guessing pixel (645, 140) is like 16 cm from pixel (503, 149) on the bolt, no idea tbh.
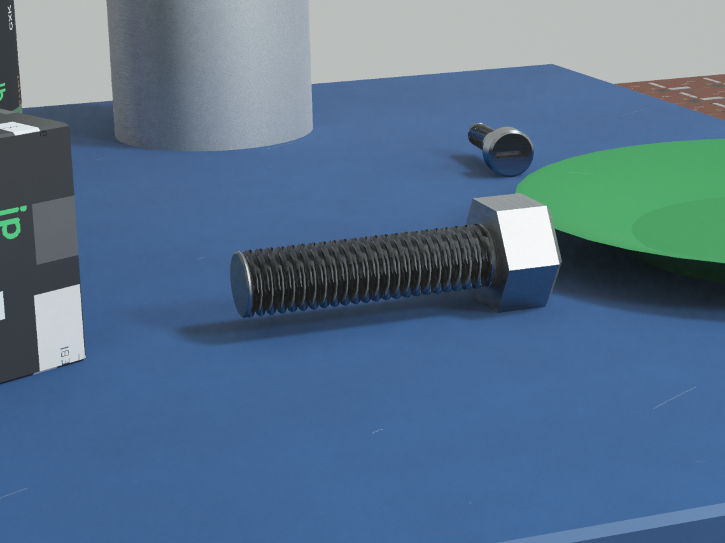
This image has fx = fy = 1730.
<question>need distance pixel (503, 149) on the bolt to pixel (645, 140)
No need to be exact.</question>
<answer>9 cm</answer>
